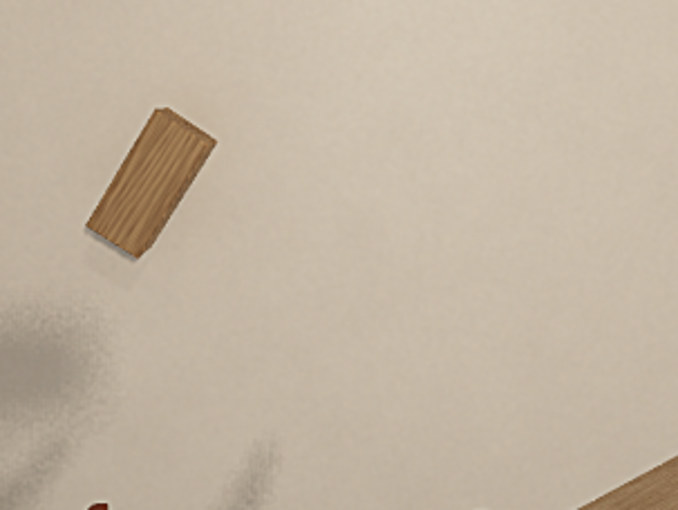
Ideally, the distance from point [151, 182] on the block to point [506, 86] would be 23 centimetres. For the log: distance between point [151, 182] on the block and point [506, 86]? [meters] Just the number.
0.237
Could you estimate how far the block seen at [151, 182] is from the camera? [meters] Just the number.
0.376
